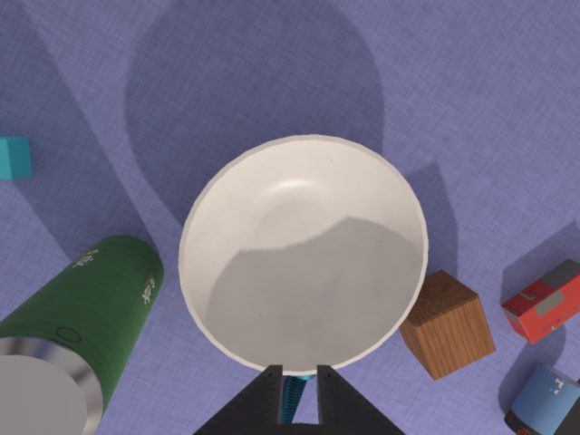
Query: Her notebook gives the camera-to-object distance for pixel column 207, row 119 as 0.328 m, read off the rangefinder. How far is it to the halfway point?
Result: It works out to 0.164 m.
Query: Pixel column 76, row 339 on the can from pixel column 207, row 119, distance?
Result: Straight line: 0.208 m.
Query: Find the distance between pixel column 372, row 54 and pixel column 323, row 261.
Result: 0.198 m
